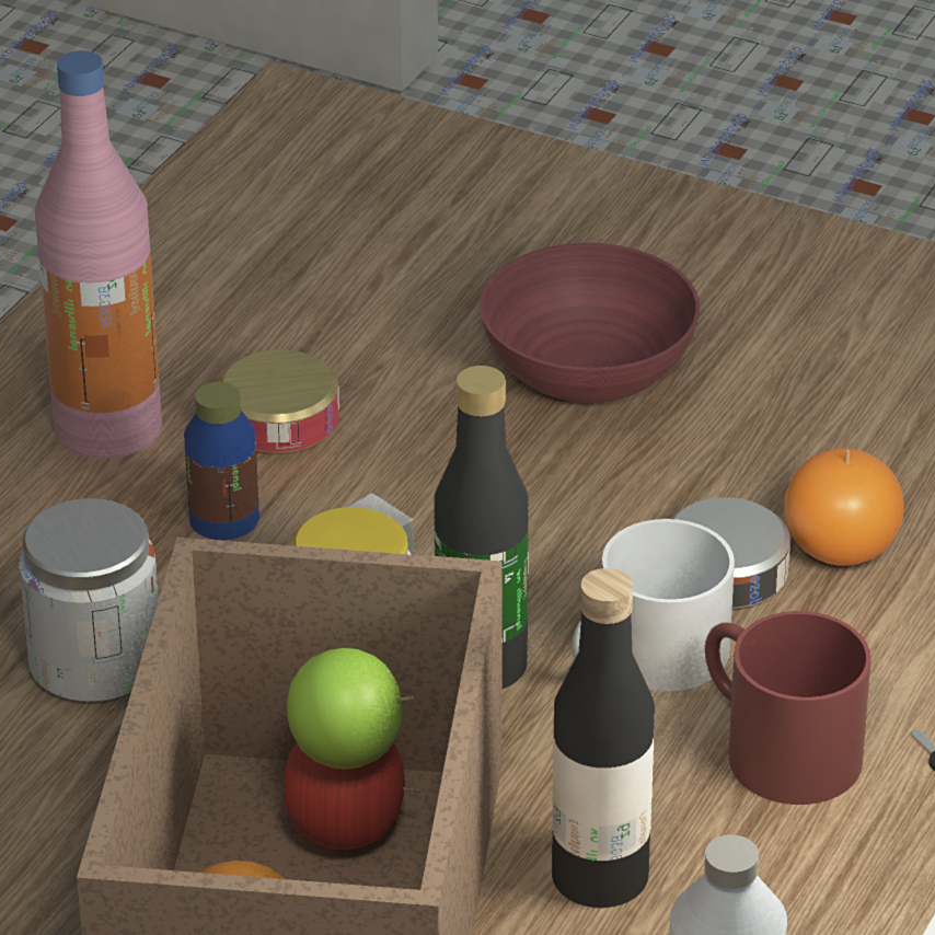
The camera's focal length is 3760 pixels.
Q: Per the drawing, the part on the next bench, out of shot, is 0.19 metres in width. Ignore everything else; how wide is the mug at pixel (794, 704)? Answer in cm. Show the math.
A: Distance from the camera ≈ 235.1 cm
Edges: (730, 719), (867, 695)
Span in the image = √((867 - 730)² + (719 - 695)²) = 139 px
Actual span = distance from the camera × span in the image / focal length = 235.1 × 139 / 3760 = 8.7 cm
